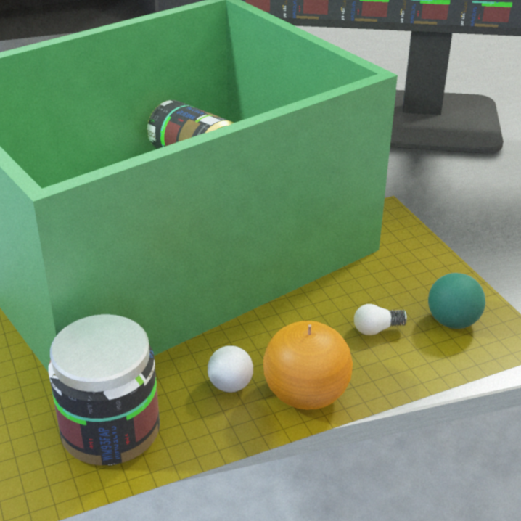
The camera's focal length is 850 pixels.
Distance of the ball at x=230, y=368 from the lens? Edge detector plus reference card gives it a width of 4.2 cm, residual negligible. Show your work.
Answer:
True span ≈ 4.2 cm (as stated)
Edge pixels: (207, 368), (252, 368)
Span in pixels = 252 - 207 = 45 px
Depth = focal length × true span / span in pixels = 850 × 4.2 / 45 = 79.3 cm
